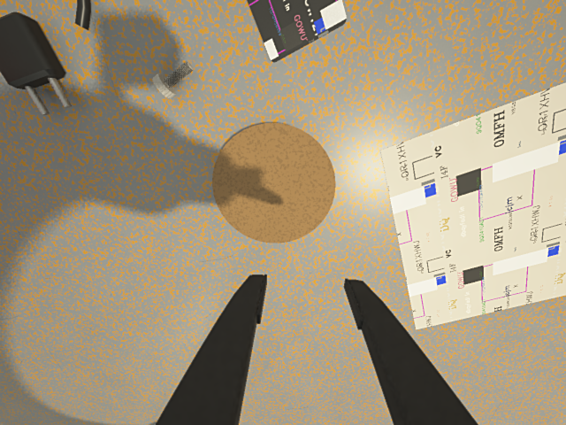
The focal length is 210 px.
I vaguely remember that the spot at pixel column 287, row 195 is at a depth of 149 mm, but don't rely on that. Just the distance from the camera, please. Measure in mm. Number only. 175
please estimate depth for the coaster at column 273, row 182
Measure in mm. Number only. 171
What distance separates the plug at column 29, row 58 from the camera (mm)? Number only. 133
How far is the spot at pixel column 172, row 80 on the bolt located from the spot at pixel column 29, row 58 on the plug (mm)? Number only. 89
